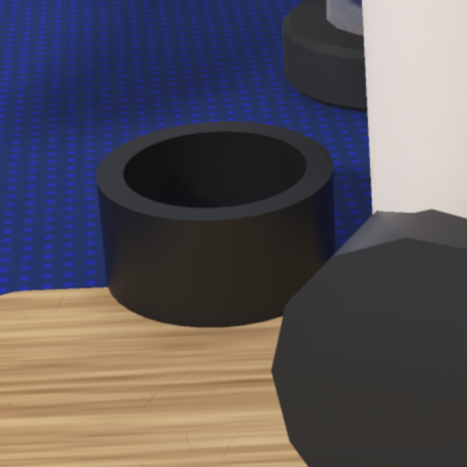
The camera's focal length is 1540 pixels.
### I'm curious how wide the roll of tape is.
95 mm

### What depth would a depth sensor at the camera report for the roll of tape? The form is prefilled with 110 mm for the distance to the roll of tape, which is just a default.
599 mm

